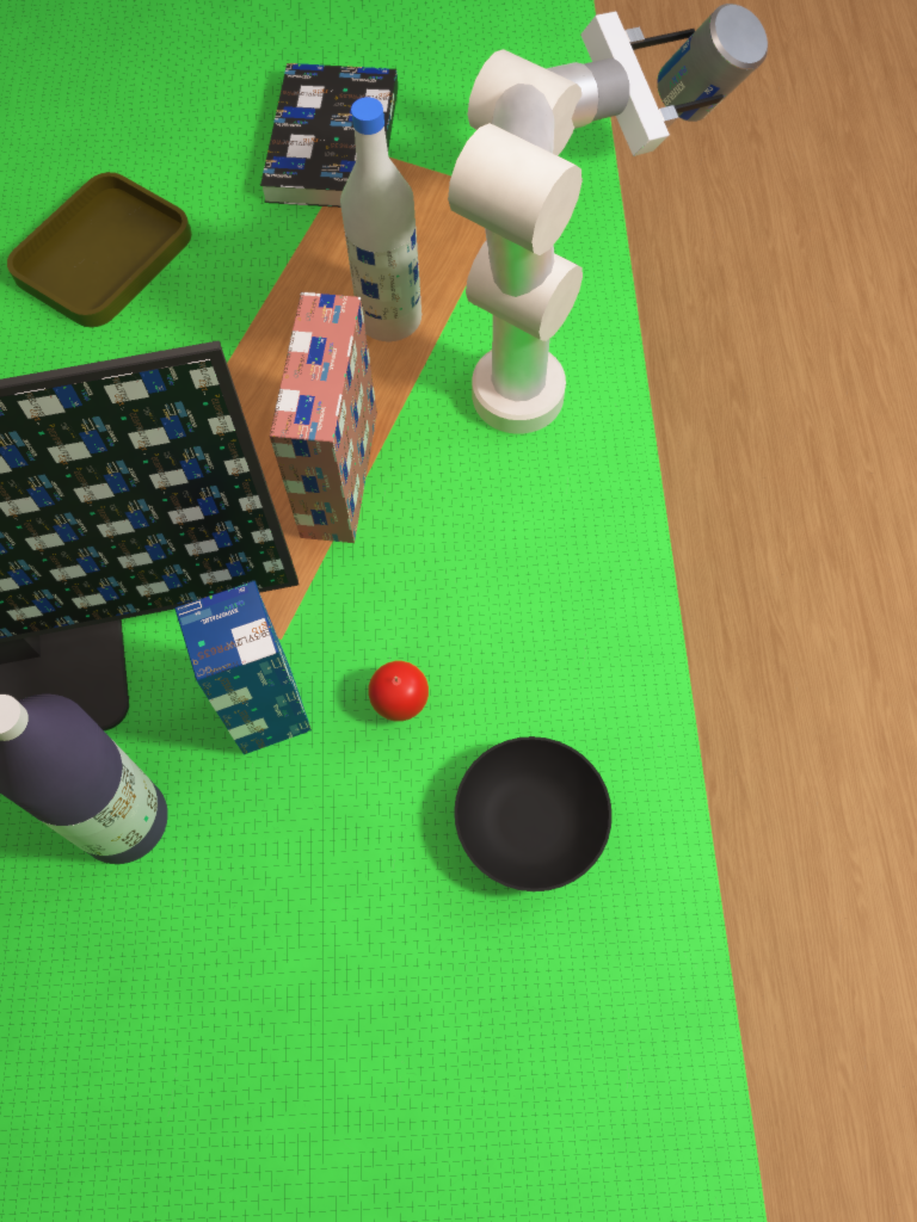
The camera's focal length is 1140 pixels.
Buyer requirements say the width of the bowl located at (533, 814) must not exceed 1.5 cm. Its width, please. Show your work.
Distance ≈ 106.4 cm
Edge pixels: (477, 759), (588, 869)
Apparent span = √((588 − 477)² + (869 − 759)²) = 156 px
Real span = distance × apparent span ÷ focal length = 106.4 × 156 ÷ 1140 = 14.6 cm
